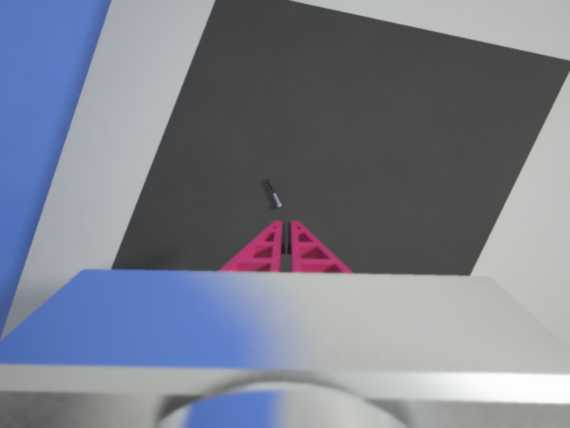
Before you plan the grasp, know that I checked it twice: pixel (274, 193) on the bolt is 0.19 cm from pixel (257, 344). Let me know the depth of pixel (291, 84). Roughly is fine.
~0.25 m

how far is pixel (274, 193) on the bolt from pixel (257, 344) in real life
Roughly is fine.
Roughly 0.19 m. The 0.19 cm figure must have the wrong number or unit.

